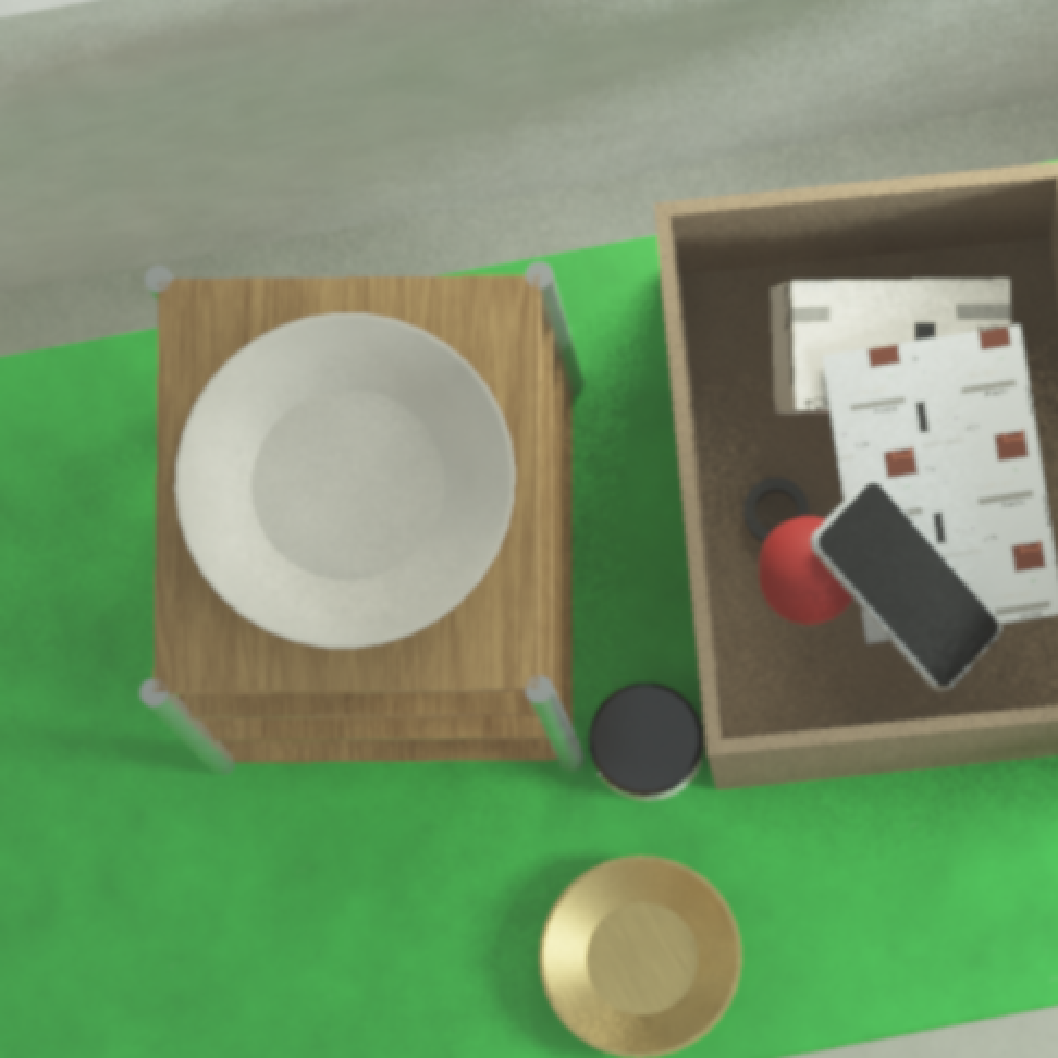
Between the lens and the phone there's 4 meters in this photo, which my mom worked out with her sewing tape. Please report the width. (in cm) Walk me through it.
Depth = 400.0 cm (from the question)
Opposite edges: (871, 615), (942, 553)
Apparent size = sqrt((942 - 871)^2 + (615 - 553)^2) = 94 px
Focal length: about 5950 px
Physical size = depth * apparent size / focal length = 400.0 * 94 / 5950 = 6.3 cm
